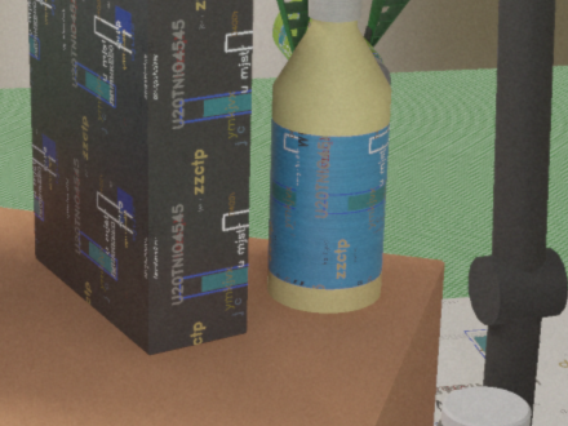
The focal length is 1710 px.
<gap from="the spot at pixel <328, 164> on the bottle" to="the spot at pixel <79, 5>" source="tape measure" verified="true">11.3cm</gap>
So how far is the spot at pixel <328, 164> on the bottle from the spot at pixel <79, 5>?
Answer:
11.3cm
